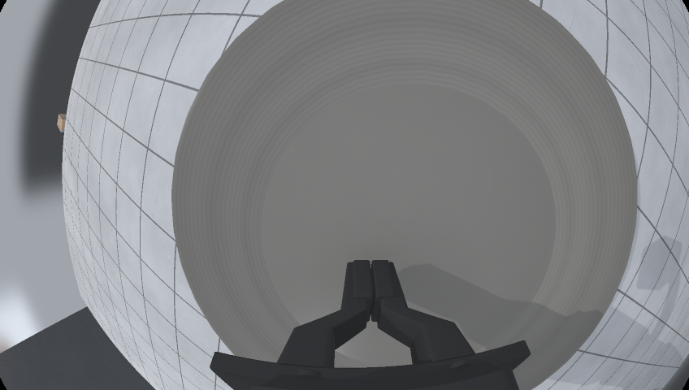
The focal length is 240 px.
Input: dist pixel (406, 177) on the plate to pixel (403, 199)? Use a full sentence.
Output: Taking depth into account, pixel (406, 177) on the plate and pixel (403, 199) are 9 millimetres apart.
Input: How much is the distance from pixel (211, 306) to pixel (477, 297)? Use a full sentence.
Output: A string stretched from pixel (211, 306) to pixel (477, 297) would measure 139 millimetres.
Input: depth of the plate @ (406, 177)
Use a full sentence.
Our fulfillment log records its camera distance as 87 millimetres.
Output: The z-distance from the camera to the plate @ (406, 177) is 87 millimetres.
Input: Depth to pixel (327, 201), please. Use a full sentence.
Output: Along the camera's viewing axis, pixel (327, 201) is 95 millimetres out.
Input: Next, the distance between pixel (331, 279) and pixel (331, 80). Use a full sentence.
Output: Pixel (331, 279) and pixel (331, 80) are 81 millimetres apart.
